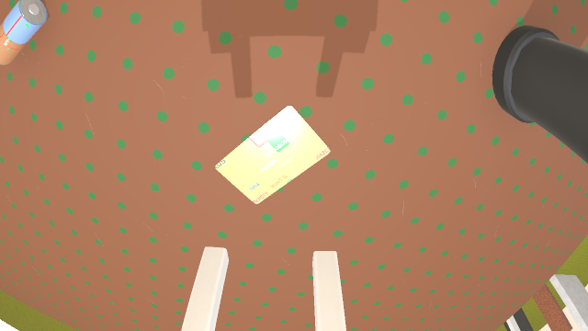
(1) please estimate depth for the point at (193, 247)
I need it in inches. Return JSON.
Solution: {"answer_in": 11.9}
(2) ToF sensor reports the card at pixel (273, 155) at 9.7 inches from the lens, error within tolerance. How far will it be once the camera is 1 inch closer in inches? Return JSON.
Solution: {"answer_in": 8.7}
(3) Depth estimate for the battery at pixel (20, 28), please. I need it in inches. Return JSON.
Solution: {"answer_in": 5.8}
